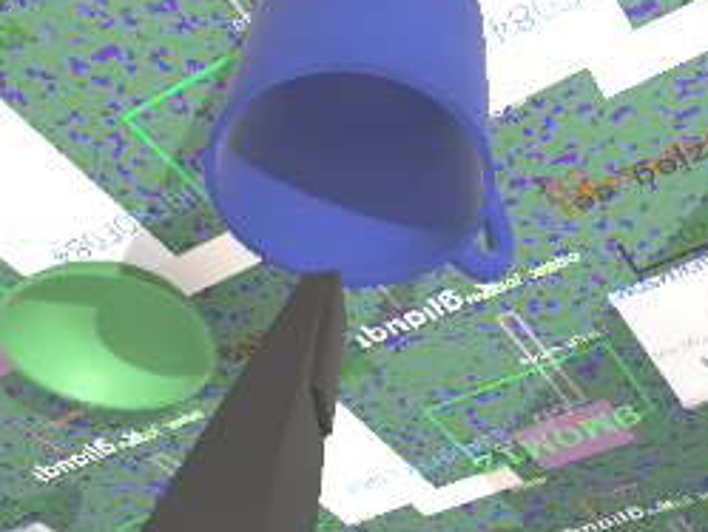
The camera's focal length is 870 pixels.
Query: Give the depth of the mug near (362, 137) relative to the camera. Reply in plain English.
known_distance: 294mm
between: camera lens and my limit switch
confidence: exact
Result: The camera is 308mm from the mug near (362, 137).
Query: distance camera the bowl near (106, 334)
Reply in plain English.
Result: About 403mm from the camera.
